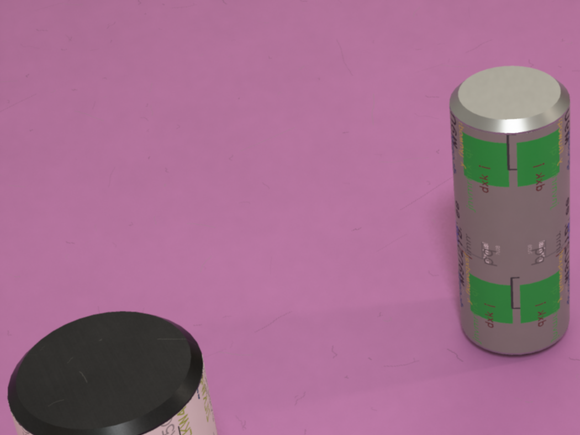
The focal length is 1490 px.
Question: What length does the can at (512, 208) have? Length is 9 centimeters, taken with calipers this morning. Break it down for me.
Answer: Physical size = 9.0 cm (given)
No estimate is needed, so the answer is 9.0 cm.
